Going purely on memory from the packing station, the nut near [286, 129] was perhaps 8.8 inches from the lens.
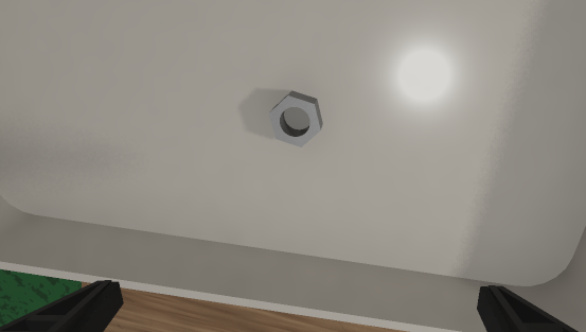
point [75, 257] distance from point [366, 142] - 5.4 inches
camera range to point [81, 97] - 7.7 inches
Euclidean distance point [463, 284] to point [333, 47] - 4.9 inches
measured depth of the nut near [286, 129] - 7 inches
